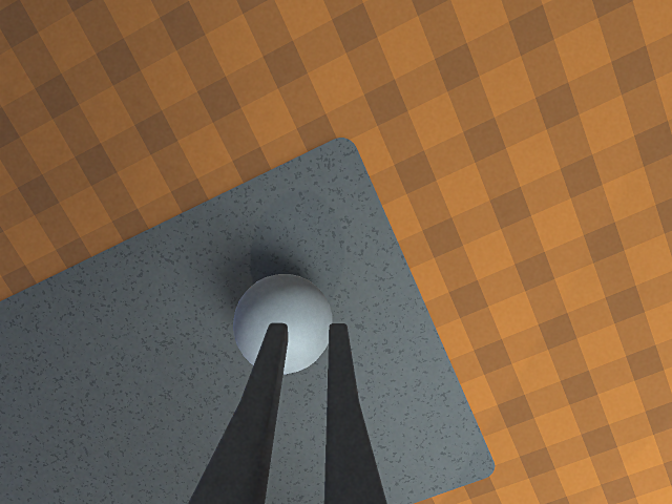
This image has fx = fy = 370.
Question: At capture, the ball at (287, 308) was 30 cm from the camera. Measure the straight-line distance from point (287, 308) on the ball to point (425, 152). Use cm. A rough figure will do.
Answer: 19 cm

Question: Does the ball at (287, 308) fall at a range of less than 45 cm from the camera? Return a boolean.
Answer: true

